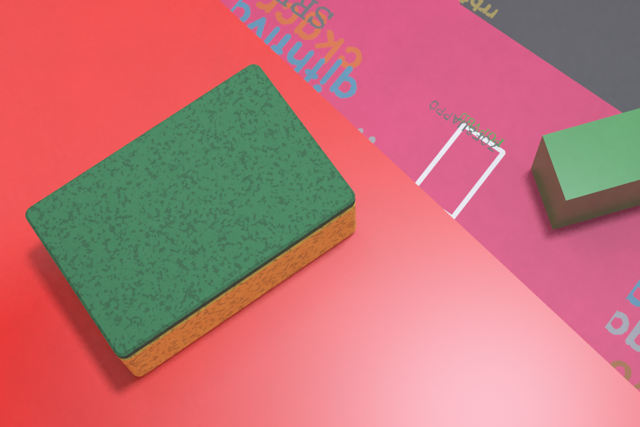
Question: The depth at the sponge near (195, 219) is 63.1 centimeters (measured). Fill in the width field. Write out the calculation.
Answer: Depth ≈ 63.1 cm (your figure)
Endpoints: (78, 297), (314, 139)
Size in the image = √((314 - 78)² + (297 - 139)²) = 284 px
Focal length ≈ 1340 px
Real size = depth × size in the image / focal length = 63.1 × 284 / 1340 = 13.4 cm
